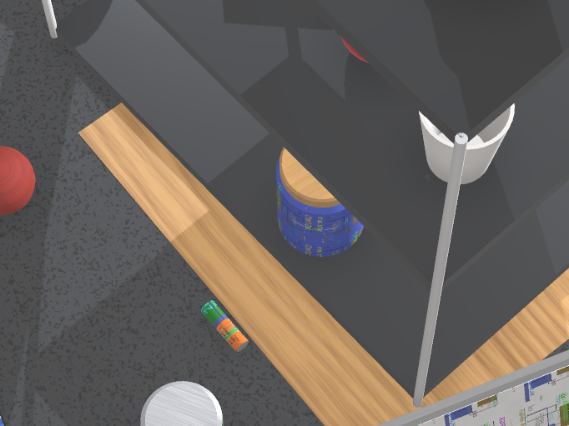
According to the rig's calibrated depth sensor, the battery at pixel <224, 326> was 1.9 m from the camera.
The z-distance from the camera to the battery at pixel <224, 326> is 1.9 m.
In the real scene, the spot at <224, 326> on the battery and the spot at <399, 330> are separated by 0.17 m, point to point.
